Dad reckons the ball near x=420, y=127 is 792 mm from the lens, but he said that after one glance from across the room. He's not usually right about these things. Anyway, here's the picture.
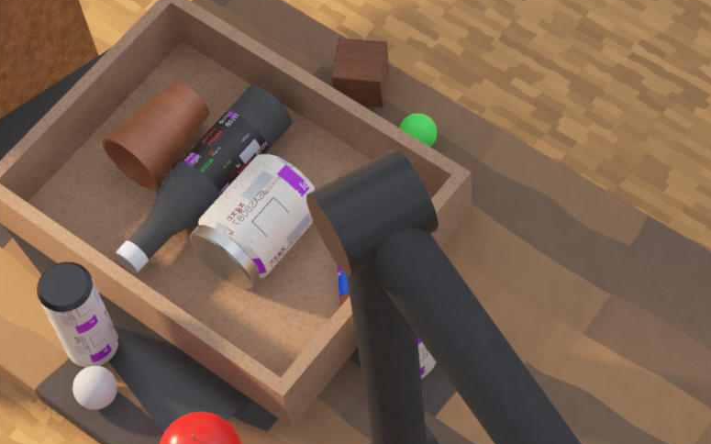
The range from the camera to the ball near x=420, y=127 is 1780 mm.
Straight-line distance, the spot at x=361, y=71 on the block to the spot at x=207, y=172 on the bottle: 200 mm.
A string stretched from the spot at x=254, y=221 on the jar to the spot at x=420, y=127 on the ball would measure 216 mm.
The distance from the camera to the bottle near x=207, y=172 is 1747 mm.
